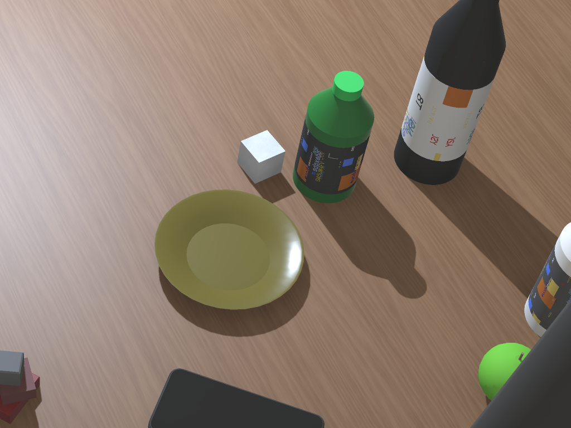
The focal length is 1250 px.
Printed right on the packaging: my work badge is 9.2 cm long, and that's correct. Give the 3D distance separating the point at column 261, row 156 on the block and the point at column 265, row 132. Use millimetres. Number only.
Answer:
36
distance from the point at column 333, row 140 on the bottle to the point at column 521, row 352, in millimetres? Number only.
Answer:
282
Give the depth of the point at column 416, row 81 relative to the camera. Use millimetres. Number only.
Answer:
1315
